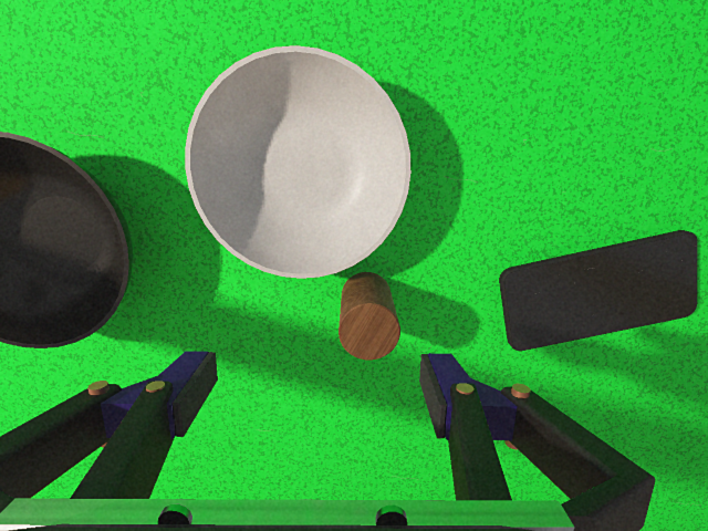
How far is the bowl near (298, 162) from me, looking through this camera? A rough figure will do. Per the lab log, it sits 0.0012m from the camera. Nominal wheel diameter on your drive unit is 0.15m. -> Roughly 0.28m. The 0.0012m figure must have the wrong number or unit.
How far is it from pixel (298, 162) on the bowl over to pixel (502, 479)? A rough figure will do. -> ~0.24m.
